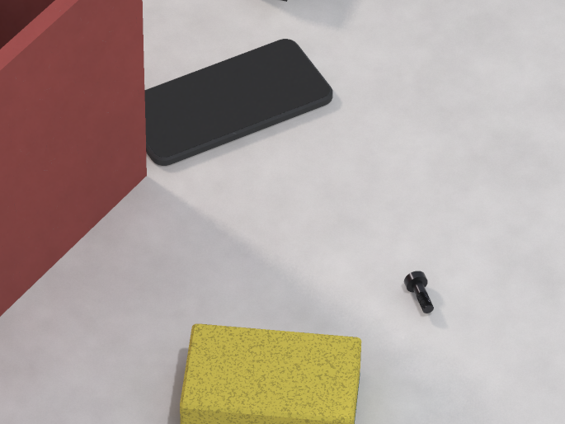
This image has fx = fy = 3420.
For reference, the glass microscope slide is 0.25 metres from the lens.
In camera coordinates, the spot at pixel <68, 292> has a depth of 2.32 metres.
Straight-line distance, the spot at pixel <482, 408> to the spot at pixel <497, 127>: 0.26 metres.
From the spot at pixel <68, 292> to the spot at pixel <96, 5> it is 0.21 metres.
